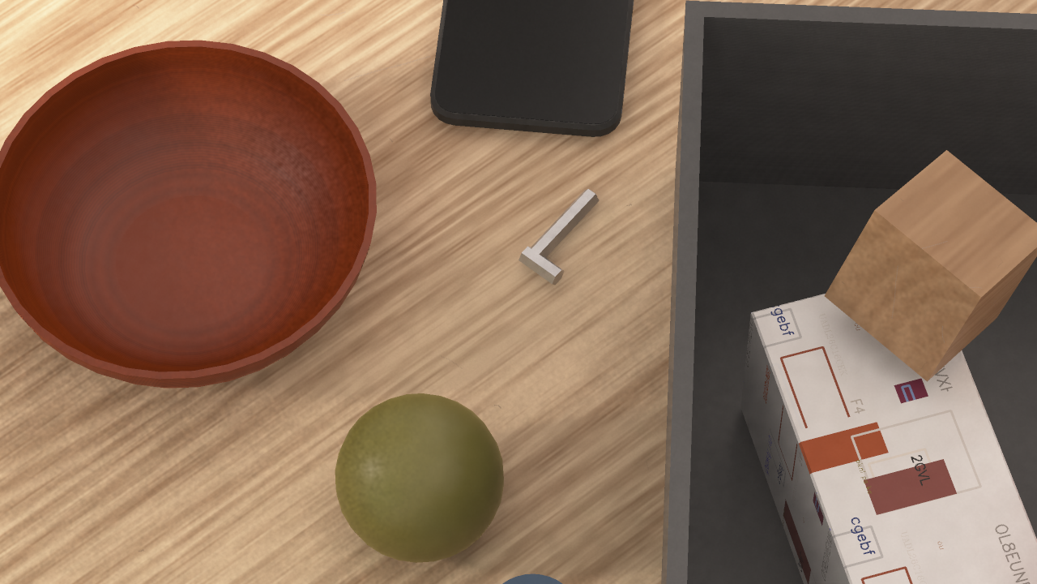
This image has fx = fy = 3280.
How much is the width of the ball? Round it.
0.06 m

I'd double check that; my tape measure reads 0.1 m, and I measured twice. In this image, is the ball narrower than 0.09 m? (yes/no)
no

